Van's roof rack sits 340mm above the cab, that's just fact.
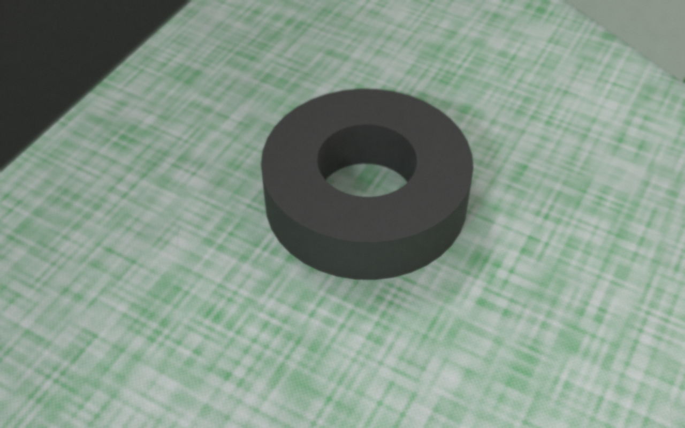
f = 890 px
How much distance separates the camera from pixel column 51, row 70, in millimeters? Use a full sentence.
Measured from the camera, pixel column 51, row 70 is 567mm away.
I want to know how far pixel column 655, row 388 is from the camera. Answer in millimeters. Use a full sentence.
The depth at pixel column 655, row 388 is 251mm.
